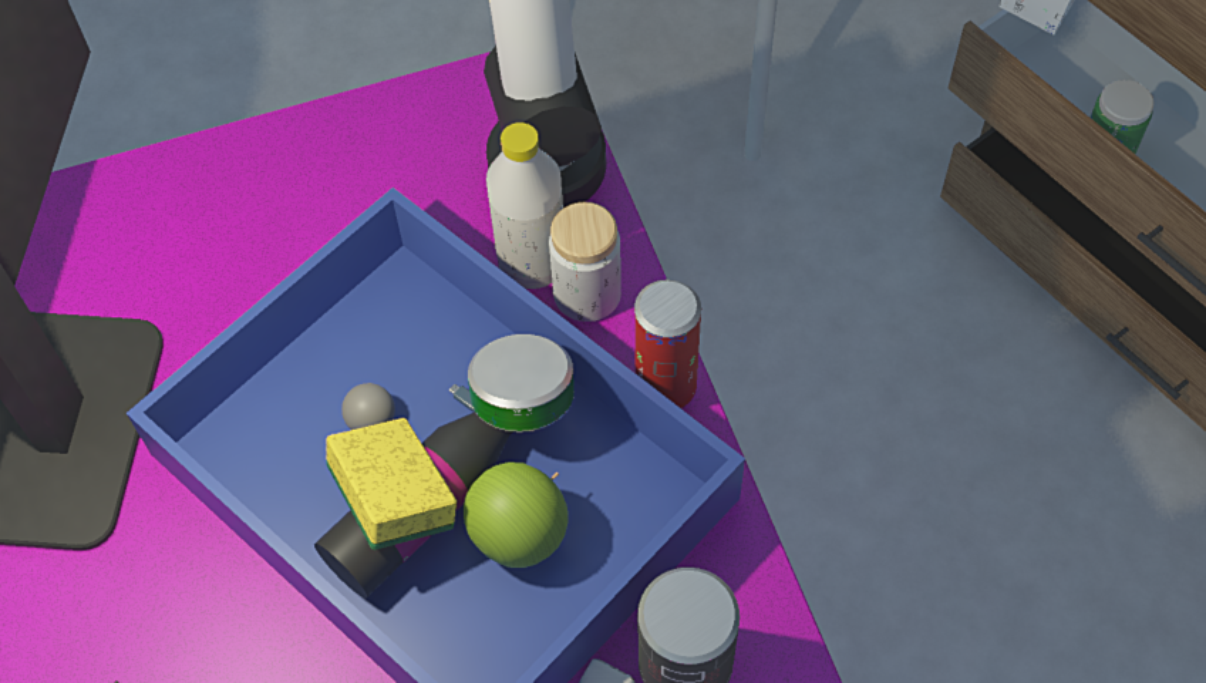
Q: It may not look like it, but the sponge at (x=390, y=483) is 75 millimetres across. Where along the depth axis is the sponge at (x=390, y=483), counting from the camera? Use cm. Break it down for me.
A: True size ≈ 7.5 cm (as stated)
Edges: (349, 504), (431, 460)
Size in the image = √((431 - 349)² + (504 - 460)²) = 93 px
Focal length ≈ 1600 px
Depth = focal length × true size / size in the image = 1600 × 7.5 / 93 = 129.0 cm
